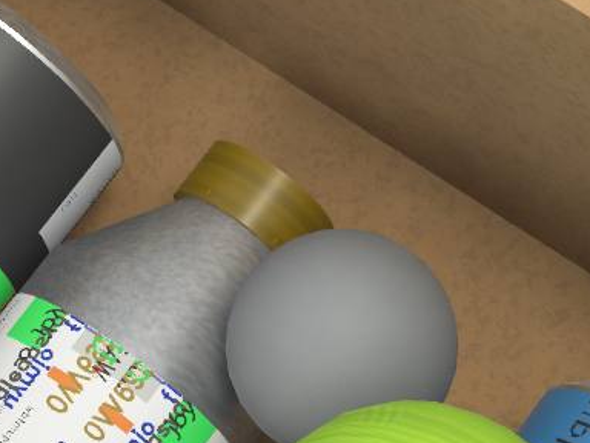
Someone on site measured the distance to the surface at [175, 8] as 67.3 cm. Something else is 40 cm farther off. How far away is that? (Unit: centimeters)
107.3
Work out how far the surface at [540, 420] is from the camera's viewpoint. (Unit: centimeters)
56.4
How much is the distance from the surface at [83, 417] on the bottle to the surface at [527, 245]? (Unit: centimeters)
13.4
